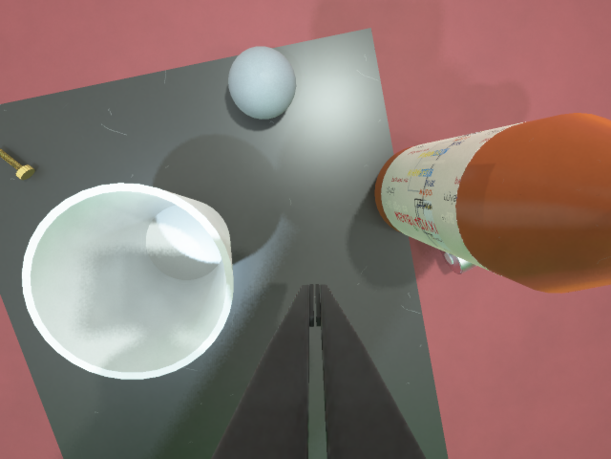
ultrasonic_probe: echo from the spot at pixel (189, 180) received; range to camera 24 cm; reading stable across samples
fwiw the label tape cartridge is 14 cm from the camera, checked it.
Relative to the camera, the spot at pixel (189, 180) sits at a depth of 24 cm.
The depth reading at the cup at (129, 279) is 21 cm.
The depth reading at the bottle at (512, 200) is 12 cm.
